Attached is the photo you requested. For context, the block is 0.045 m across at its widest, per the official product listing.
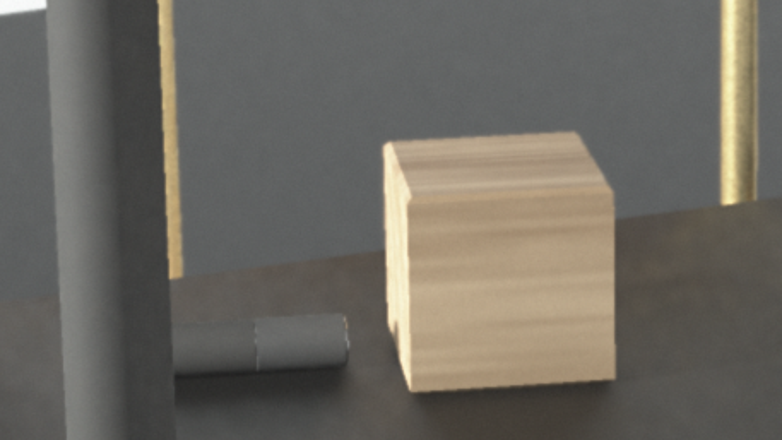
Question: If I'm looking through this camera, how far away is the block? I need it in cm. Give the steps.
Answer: Physical size ≈ 4.5 cm (as stated)
Edge pixels: (388, 269), (613, 257)
Apparent size = sqrt((613 - 388)^2 + (269 - 257)^2) = 225 px
Focal length ≈ 3060 px
Depth = focal length * physical size / apparent size = 3060 * 4.5 / 225 = 61.2 cm
